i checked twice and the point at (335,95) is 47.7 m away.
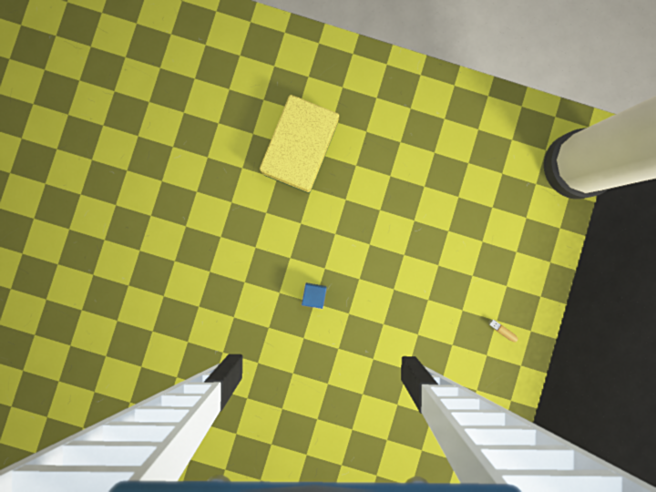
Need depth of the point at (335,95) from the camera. Roughly 47.7 centimeters. The 47.7 m figure must have the wrong number or unit.
